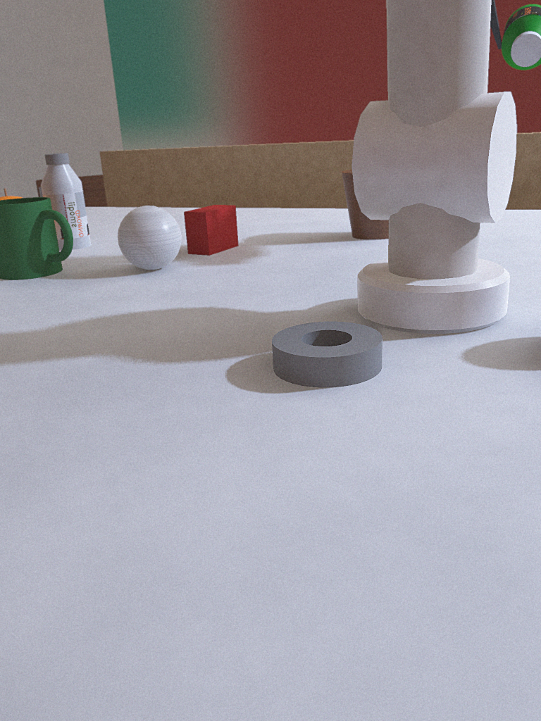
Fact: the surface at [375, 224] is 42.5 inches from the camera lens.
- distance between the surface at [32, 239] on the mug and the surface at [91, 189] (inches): 118.8
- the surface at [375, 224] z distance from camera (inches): 42.5
